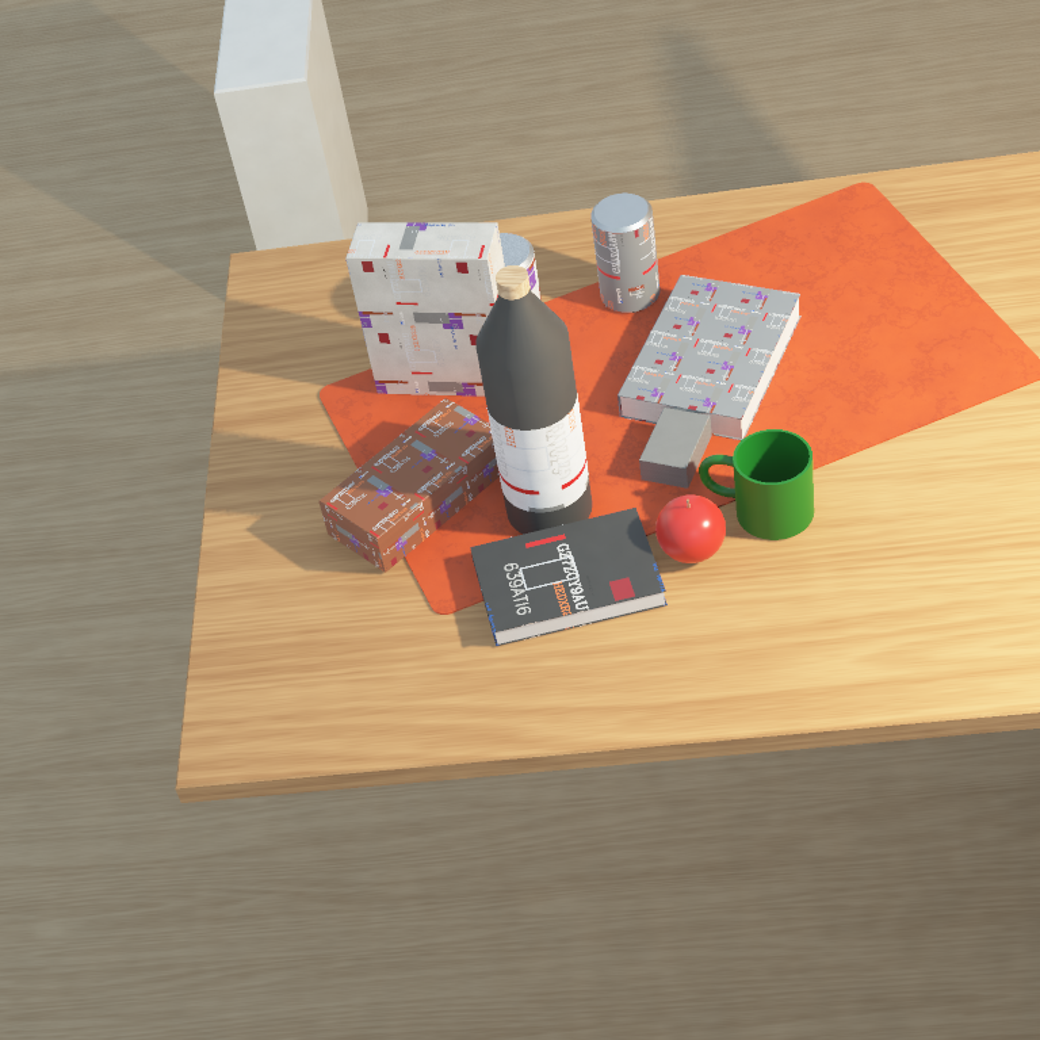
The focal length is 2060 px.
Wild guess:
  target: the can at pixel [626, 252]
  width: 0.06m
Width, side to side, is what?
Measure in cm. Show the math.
Depth ≈ 222.8 cm
Endpoints: (595, 256), (656, 249)
Size in pixels = √((656 - 595)² + (256 - 249)²) = 61 px
Real size = depth × size in pixels / focal length = 222.8 × 61 / 2060 = 6.6 cm
